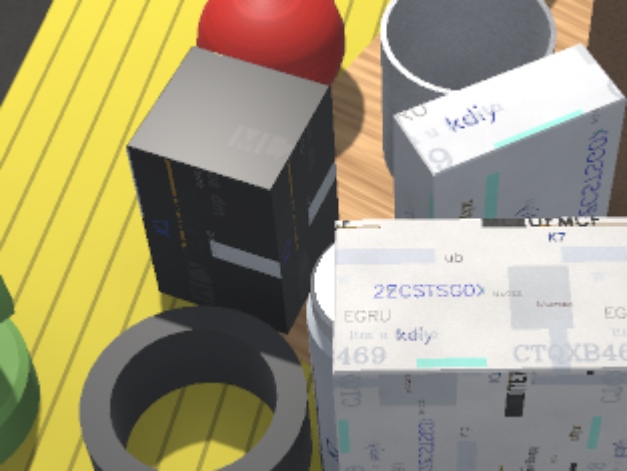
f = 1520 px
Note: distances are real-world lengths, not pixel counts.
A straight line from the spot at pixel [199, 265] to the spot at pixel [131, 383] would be 69 millimeters long.
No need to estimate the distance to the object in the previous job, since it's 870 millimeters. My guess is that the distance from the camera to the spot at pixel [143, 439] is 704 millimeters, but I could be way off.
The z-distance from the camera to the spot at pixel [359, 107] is 862 millimeters.
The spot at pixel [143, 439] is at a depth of 741 millimeters.
